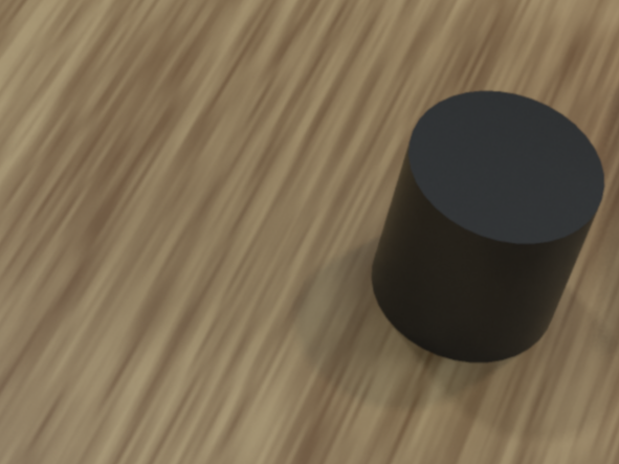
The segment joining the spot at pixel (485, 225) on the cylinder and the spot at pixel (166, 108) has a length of 85 mm.
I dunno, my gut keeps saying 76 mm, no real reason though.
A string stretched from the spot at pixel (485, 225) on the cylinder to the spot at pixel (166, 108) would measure 85 mm.
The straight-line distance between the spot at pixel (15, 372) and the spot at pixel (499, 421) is 90 mm.
